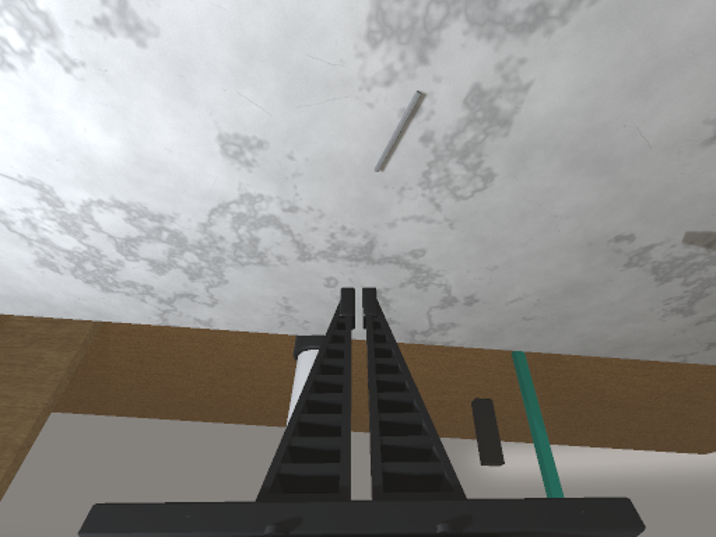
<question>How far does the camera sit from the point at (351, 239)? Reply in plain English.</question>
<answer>The camera is separated from the point at (351, 239) by 36.1 centimeters.</answer>
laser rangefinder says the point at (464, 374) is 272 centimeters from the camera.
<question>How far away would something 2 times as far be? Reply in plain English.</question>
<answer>It works out to 544 centimeters.</answer>
